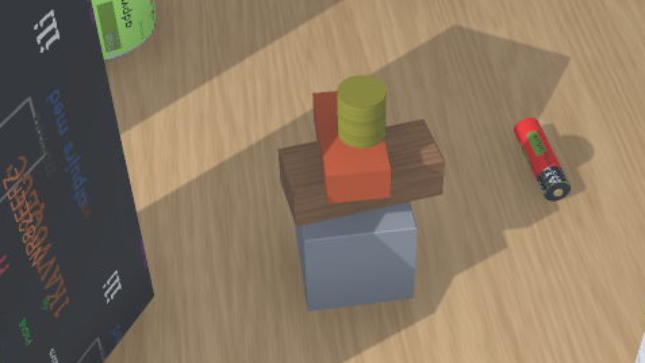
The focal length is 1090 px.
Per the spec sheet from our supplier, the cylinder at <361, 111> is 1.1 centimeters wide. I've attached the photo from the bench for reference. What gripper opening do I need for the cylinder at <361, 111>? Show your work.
Actual size ≈ 1.1 cm (your figure)
No estimate is needed, so the answer is 1.1 cm.
